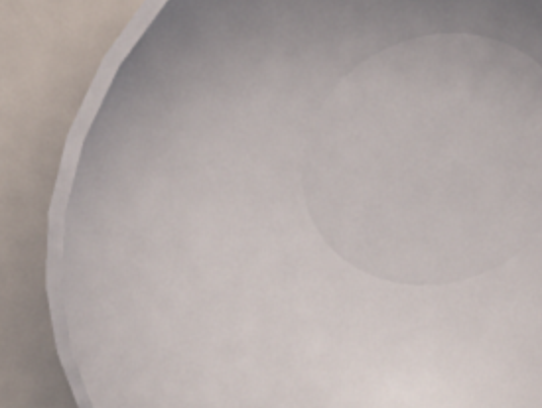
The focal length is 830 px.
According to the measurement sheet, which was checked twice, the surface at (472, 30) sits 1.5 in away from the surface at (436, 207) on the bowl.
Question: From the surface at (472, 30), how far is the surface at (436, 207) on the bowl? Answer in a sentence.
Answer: It comes to 1.5 in.

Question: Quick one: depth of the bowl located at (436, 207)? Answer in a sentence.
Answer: The camera is 7 in from the bowl located at (436, 207).

